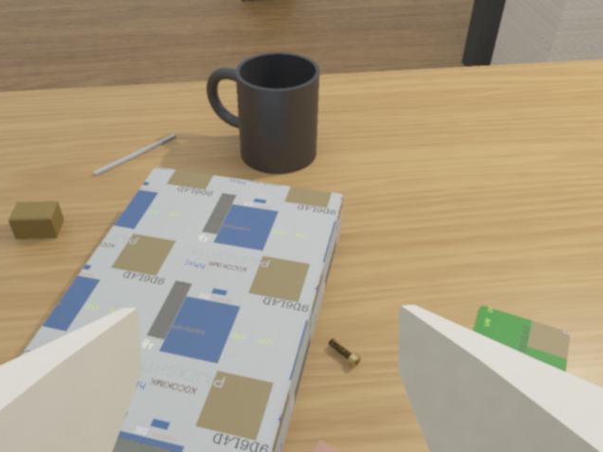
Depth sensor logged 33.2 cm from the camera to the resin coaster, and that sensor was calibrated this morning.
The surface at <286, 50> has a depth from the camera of 239.9 cm.
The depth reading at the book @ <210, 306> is 33.2 cm.
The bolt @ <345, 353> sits 34.6 cm from the camera.
